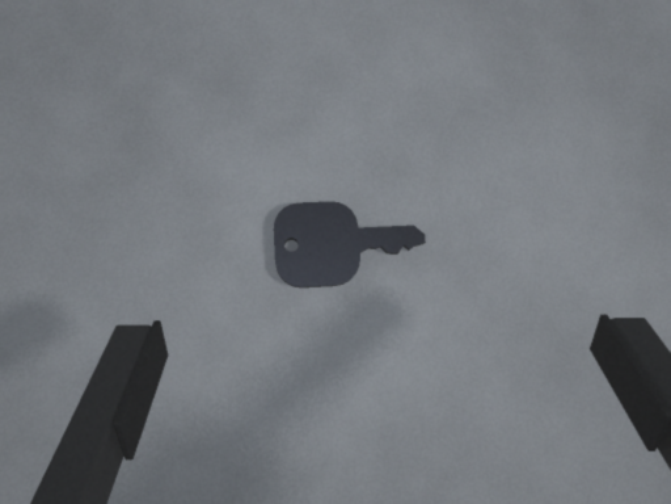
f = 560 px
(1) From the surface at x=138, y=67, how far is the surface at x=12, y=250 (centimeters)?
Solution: 6.4cm
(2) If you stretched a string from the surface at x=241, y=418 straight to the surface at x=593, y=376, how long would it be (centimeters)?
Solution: 10.1cm
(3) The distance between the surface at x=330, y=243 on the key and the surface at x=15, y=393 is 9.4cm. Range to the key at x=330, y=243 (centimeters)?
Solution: 15.9cm
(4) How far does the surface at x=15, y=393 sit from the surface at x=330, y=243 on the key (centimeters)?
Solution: 9.4cm
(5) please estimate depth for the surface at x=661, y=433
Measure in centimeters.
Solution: 9.4cm
